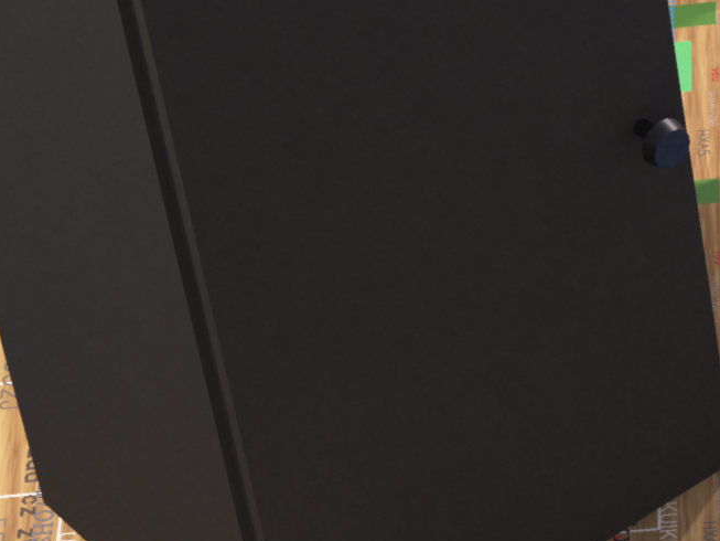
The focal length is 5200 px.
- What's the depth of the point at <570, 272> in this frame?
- 283cm
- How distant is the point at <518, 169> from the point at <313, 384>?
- 16cm
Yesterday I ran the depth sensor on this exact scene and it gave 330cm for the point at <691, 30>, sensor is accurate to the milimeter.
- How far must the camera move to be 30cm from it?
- 300cm
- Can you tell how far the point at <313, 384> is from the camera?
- 275cm
